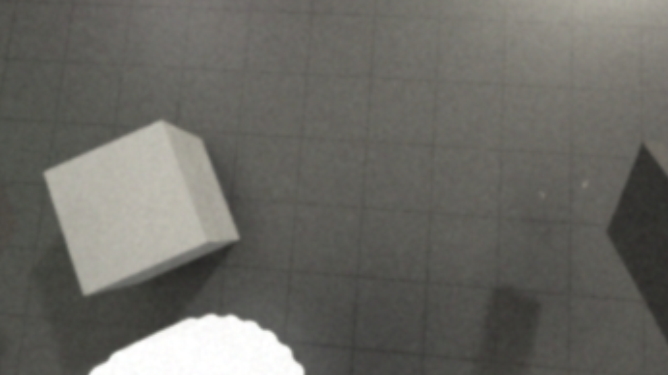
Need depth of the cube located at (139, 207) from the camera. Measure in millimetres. approximately 114 millimetres
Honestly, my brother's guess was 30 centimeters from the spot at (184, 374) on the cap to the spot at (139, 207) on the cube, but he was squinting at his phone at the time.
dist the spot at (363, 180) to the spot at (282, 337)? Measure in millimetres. approximately 40 millimetres
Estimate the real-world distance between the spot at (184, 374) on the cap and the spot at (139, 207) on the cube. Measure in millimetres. approximately 32 millimetres
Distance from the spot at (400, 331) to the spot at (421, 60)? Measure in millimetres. approximately 62 millimetres
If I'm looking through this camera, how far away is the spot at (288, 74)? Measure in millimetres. approximately 139 millimetres
